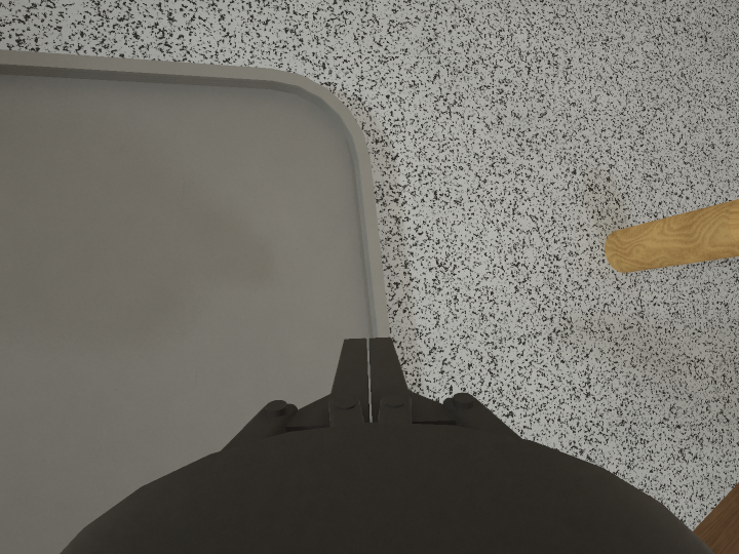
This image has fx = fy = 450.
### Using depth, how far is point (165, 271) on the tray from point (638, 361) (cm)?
Approximately 29 cm

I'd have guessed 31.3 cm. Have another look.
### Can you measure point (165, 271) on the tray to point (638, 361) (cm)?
Approximately 29 cm

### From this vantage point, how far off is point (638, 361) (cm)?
Approximately 29.3 cm

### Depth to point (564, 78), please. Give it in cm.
Approximately 30.1 cm

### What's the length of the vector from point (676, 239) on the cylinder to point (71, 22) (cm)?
Approximately 32.9 cm

